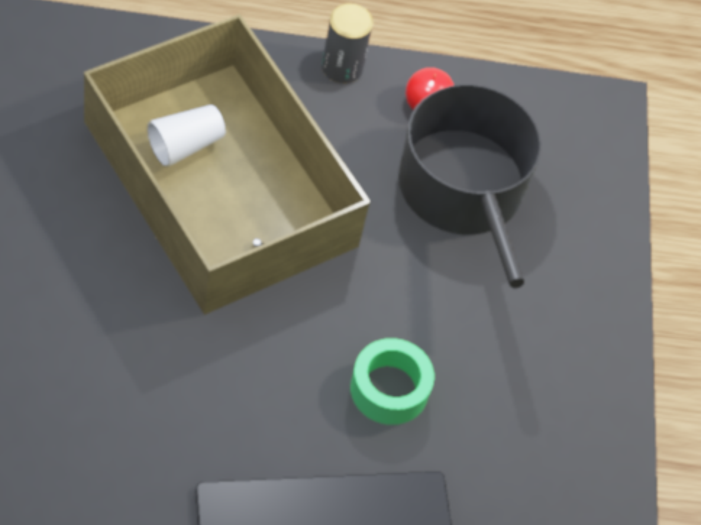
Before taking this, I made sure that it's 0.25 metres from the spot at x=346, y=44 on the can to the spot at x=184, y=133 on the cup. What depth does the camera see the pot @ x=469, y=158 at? 2.39 metres.
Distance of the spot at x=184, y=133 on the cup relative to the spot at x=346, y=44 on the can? Straight line: 0.25 metres.
